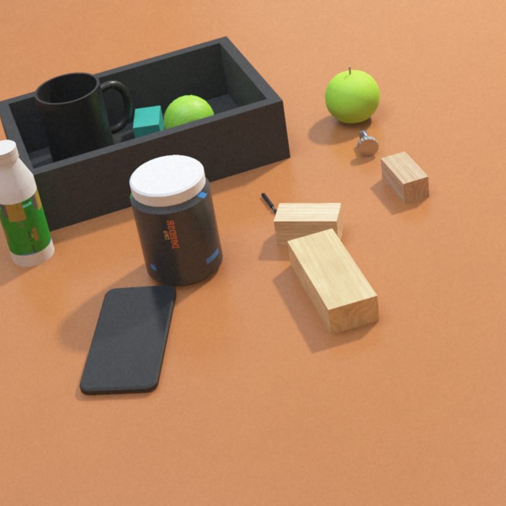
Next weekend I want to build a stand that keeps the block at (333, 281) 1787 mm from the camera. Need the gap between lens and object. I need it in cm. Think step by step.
True span ≈ 5.3 cm
Endpoints: (308, 295), (357, 266)
Span in the image = √((357 - 308)² + (295 - 266)²) = 57 px
Focal length ≈ 1140 px
Depth = focal length × true span / span in the image = 1140 × 5.3 / 57 = 106.0 cm
